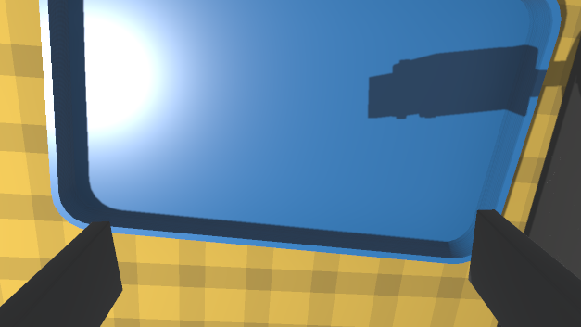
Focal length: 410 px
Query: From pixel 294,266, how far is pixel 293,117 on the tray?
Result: 124 mm
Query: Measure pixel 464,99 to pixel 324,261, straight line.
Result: 163 mm
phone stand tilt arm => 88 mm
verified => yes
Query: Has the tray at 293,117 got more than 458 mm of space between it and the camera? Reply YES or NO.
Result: NO
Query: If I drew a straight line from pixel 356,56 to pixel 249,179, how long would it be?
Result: 116 mm
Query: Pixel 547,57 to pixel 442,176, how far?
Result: 103 mm
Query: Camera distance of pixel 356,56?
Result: 279 mm
